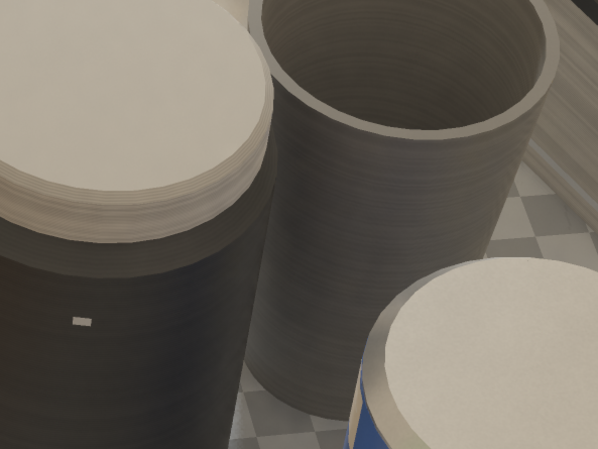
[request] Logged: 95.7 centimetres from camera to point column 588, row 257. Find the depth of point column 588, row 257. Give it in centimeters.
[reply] That's 95.7 centimetres.
